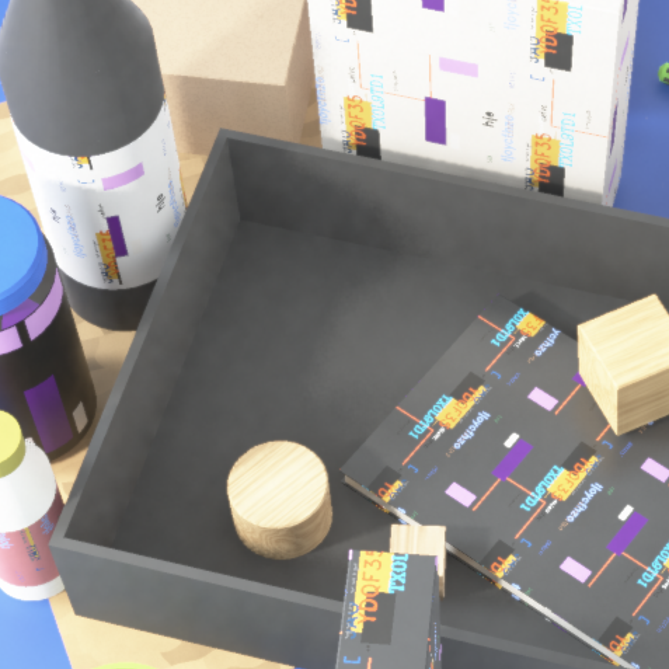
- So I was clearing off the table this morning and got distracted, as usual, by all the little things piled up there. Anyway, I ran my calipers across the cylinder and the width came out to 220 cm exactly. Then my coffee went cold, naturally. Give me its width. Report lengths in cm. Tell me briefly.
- 220 cm can't be right. It looks like about 4.8 cm.
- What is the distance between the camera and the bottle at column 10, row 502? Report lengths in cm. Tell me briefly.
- Estimated at 93.5 cm.
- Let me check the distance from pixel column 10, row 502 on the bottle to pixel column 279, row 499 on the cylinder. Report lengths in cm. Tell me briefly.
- They're about 13.5 cm apart.
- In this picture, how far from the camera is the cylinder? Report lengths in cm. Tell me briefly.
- 100 cm from the camera.
